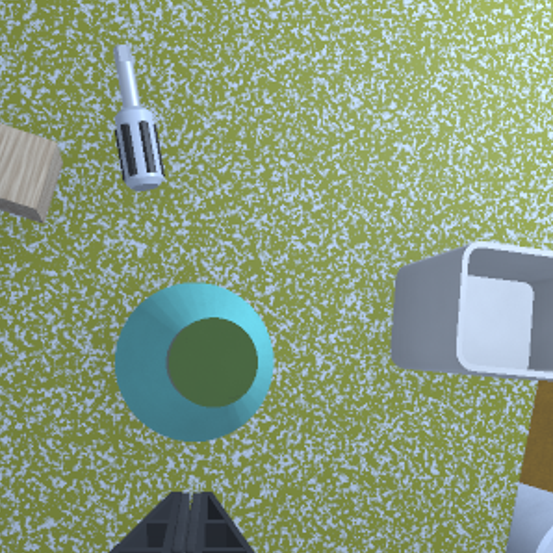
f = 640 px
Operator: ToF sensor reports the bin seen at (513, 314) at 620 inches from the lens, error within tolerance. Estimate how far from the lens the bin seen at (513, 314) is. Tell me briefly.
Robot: About 16.6 inches, going by the photo. Is 620 inches a typo?
